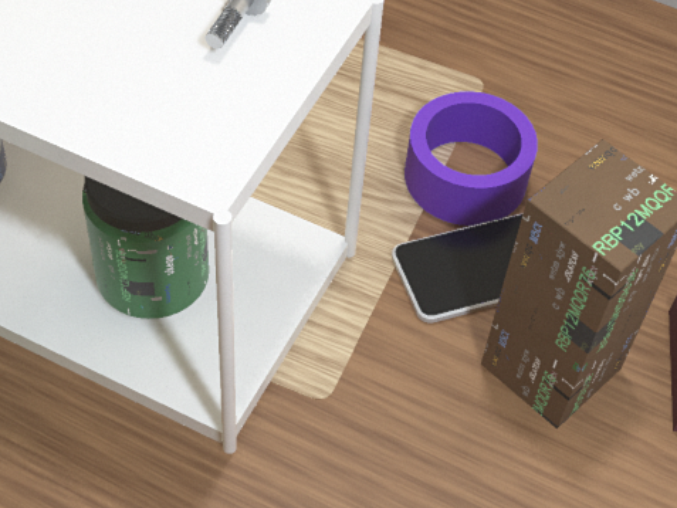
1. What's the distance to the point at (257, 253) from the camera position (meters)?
0.972 meters
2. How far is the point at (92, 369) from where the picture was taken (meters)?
0.904 meters
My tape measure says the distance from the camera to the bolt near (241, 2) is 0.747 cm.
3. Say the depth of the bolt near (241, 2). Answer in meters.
Roughly 0.747 meters. The 0.747 cm figure must have the wrong number or unit.
